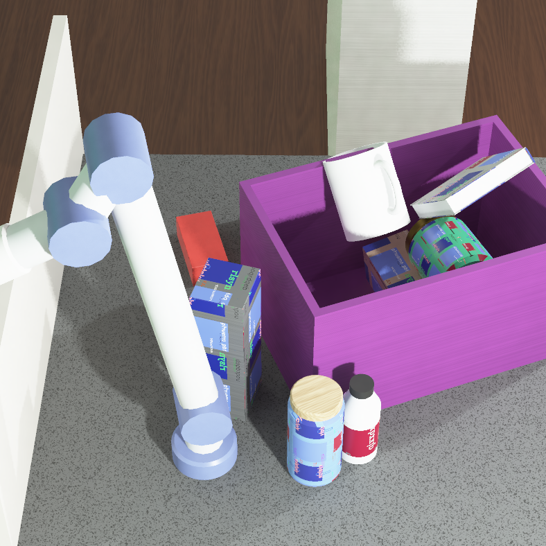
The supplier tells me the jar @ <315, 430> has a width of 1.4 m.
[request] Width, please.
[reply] That 1.4 m doesn't fit this picture. I'd estimate 0.07 m.
